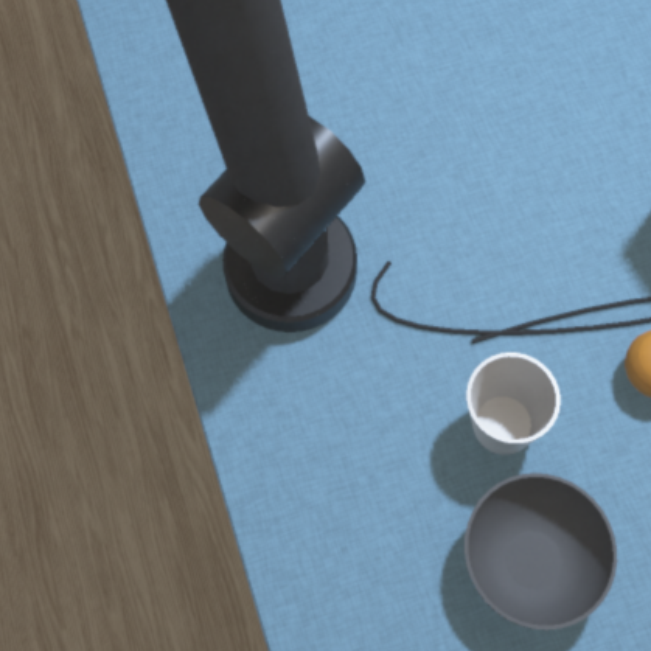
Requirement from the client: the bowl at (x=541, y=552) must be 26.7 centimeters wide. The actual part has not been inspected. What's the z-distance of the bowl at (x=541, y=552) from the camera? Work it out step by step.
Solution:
Physical span ≈ 12.2 cm
Edge pixels: (465, 550), (616, 550)
Span in pixels = 616 - 465 = 151 px
Focal length ≈ 1290 px
Distance = focal length × physical span / span in pixels = 1290 × 12.2 / 151 = 104.2 cm
